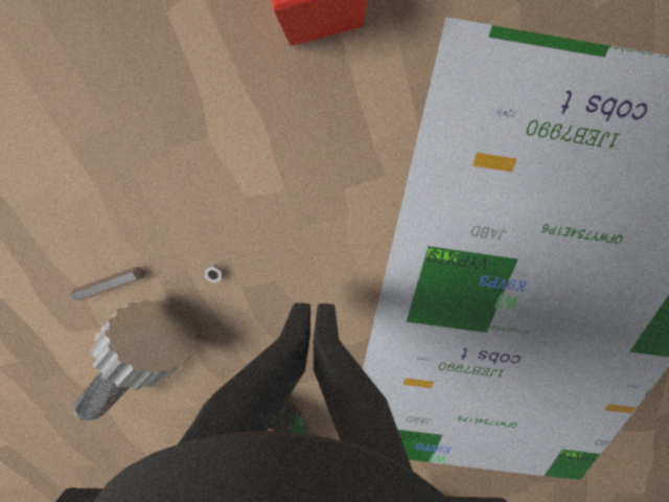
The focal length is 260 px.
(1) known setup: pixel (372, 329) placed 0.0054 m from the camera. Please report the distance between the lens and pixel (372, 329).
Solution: 0.0054 m can't be right. It looks like about 0.175 m.
